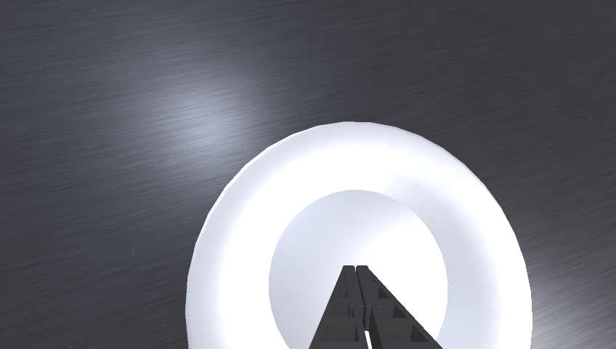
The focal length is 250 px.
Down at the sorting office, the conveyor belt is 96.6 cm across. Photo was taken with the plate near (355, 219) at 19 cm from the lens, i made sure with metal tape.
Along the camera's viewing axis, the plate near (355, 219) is 19 cm out.
